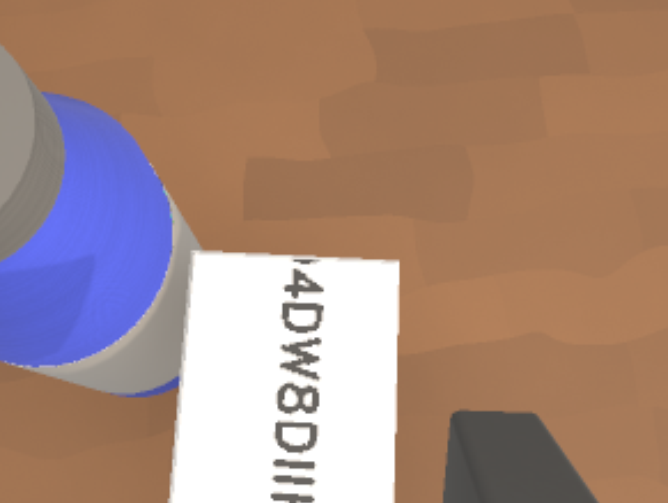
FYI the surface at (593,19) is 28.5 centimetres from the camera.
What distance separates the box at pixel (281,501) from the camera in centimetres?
roughly 16.8 centimetres
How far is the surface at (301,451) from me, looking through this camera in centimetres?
roughly 17 centimetres
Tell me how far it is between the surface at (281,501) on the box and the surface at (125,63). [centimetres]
roughly 16.4 centimetres
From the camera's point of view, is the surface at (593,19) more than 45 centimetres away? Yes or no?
no
